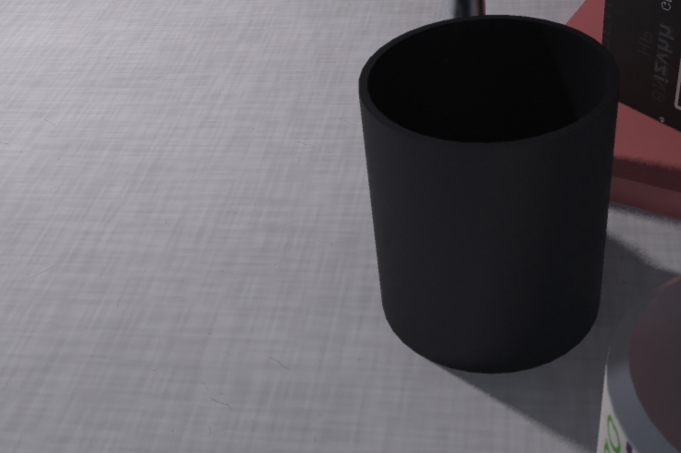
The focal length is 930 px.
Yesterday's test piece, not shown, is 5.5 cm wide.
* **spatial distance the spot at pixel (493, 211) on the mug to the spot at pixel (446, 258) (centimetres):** 2.6
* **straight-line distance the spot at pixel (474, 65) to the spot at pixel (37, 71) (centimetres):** 30.8
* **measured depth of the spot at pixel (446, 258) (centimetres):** 30.3
